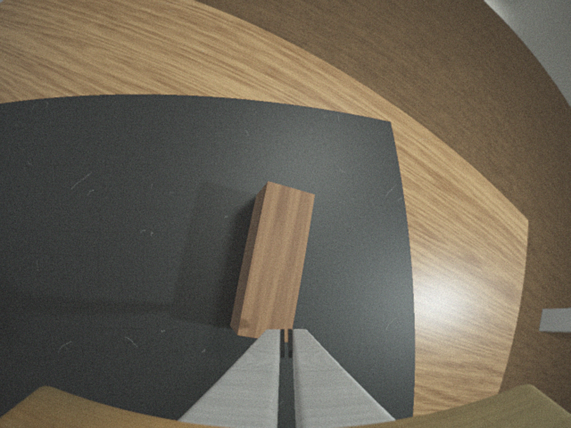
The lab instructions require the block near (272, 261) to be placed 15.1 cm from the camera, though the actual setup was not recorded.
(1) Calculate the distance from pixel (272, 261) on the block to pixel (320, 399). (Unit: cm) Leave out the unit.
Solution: 9.3
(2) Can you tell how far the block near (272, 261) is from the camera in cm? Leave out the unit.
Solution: 16.4
